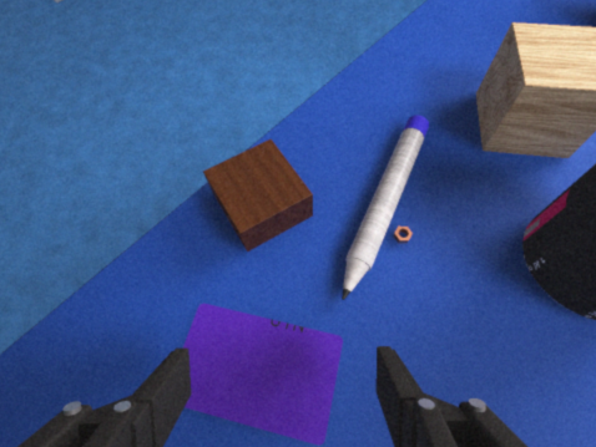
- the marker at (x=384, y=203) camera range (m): 0.219
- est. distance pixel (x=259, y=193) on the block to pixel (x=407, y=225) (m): 0.097
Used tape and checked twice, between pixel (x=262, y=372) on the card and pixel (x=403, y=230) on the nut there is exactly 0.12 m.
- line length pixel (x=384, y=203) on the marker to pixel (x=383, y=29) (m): 1.745
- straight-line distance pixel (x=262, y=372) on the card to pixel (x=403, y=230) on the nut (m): 0.12
